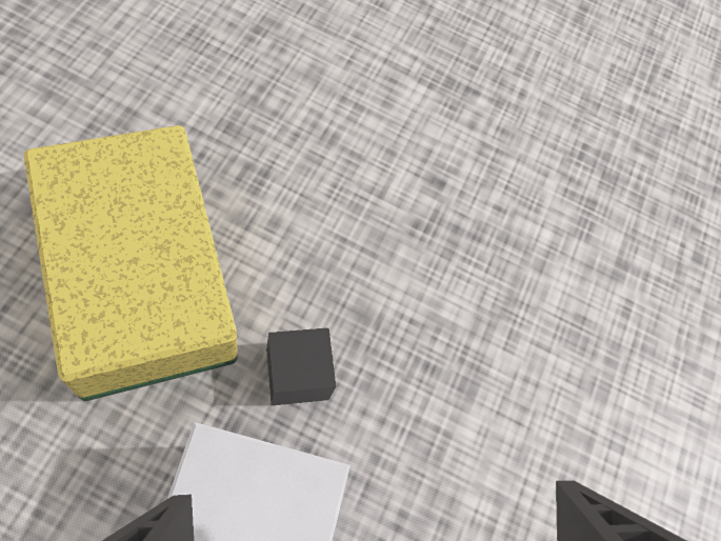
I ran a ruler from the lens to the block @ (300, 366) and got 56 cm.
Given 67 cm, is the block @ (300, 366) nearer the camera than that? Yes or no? yes
